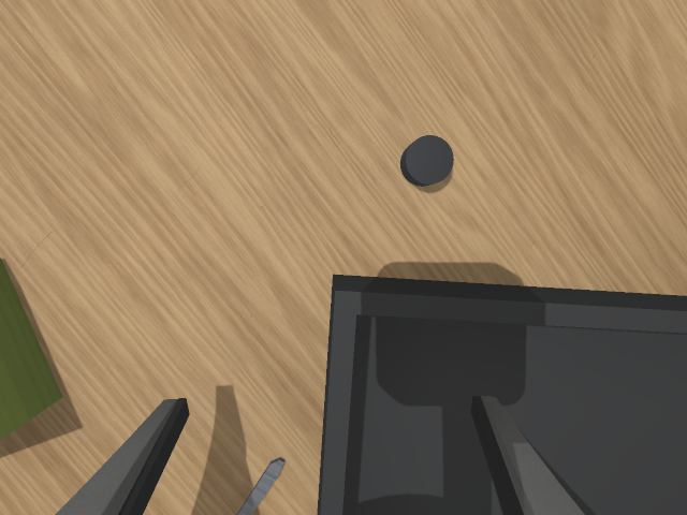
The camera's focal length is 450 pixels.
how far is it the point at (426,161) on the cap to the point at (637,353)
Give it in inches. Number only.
4.2
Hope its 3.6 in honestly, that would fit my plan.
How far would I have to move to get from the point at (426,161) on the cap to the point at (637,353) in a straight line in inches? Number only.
4.2
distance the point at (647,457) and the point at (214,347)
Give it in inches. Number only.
6.6
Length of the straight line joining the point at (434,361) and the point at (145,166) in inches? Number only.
4.8
